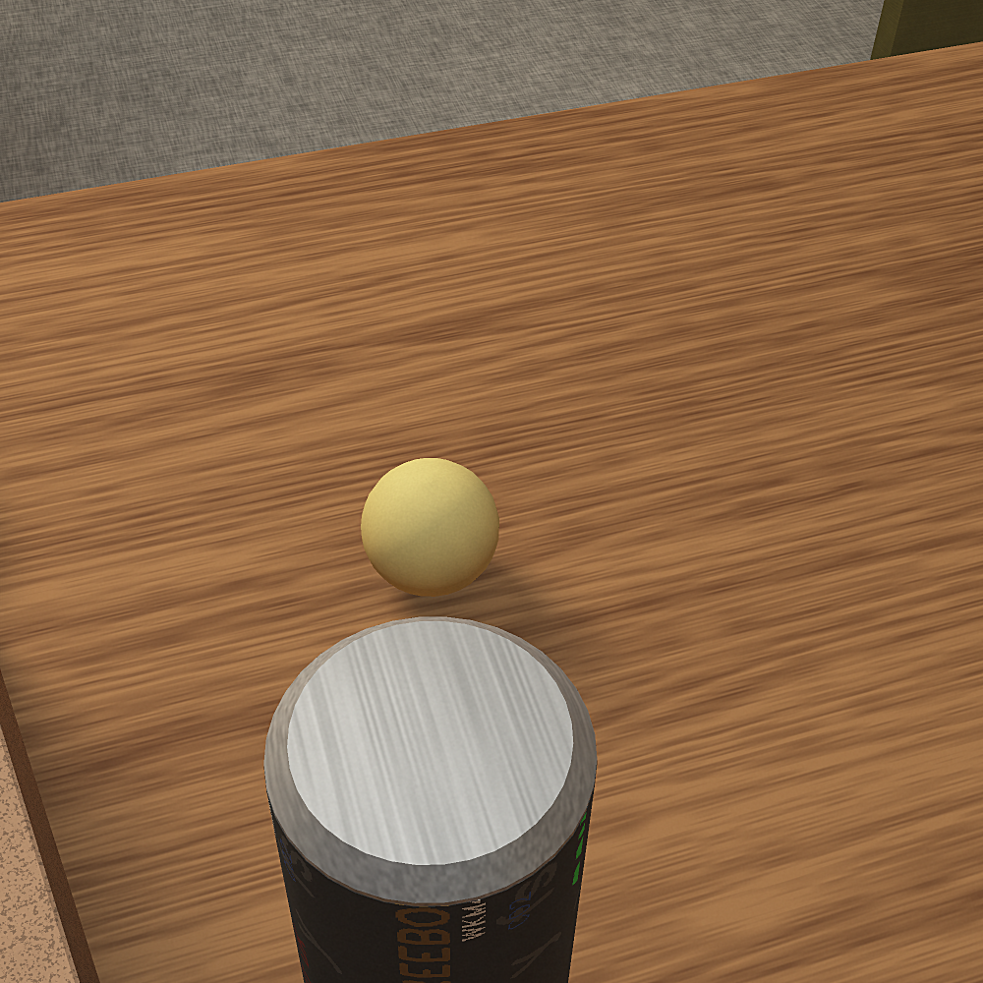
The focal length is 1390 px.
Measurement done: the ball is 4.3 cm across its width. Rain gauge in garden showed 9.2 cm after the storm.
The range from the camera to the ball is 42.4 cm.
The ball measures 4.3 cm across.
